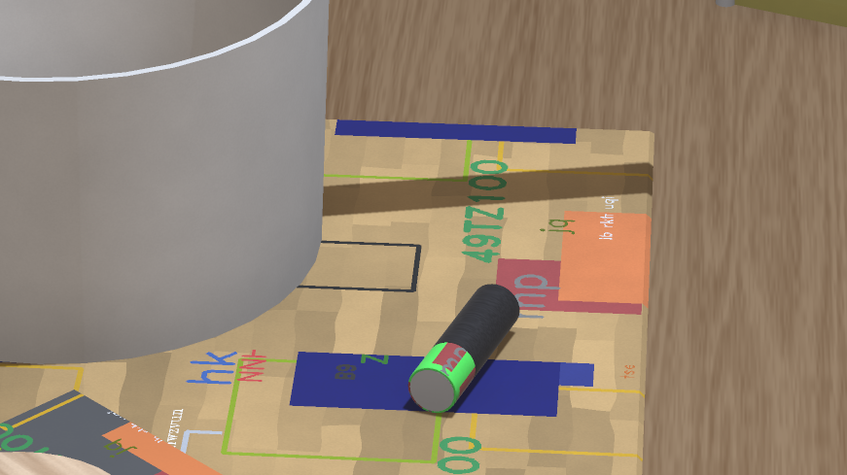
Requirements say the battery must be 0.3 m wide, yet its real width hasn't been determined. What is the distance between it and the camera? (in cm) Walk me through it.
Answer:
Real span ~ 1.8 cm
Edges: (443, 333), (483, 362)
Span in pixels = sqrt((483 - 443)**2 + (362 - 333)**2) = 49 px
Focal length ~ 4480 px
Depth = focal length * real span / span in pixels = 4480 * 1.8 / 49 = 164.6 cm
